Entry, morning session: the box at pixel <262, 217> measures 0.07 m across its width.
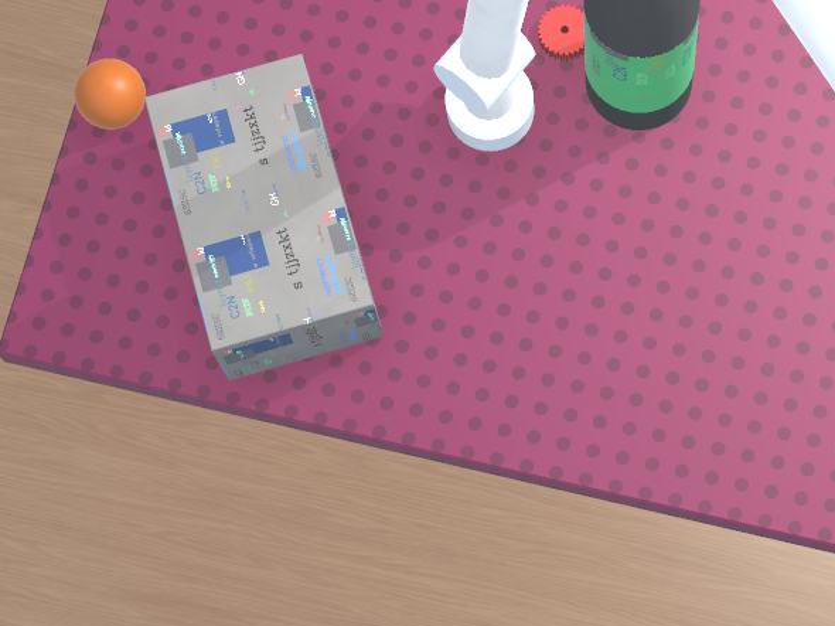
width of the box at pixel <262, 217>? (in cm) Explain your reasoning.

True span ≈ 7.0 cm (your figure)
So the width is 7.0 cm.
